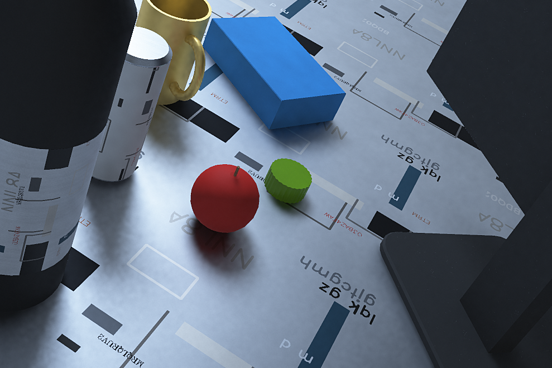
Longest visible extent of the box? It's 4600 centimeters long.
That 4600 centimeters doesn't fit this picture. I'd estimate 16.5 centimeters.
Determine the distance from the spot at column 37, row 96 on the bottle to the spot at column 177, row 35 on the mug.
31.6 centimeters
